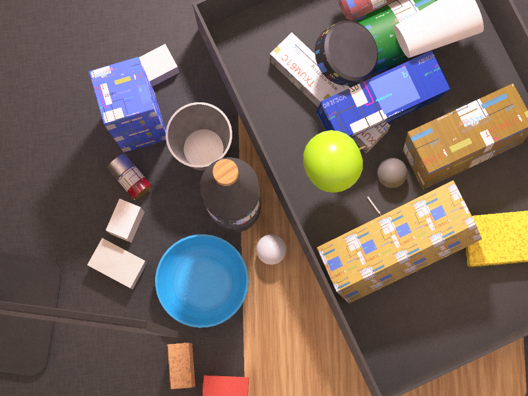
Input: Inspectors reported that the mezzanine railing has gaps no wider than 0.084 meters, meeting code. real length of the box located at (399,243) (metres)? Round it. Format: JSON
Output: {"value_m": 0.2}
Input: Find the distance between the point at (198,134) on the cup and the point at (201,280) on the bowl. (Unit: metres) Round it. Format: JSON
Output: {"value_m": 0.2}
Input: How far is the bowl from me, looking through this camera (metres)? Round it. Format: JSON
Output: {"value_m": 1.6}
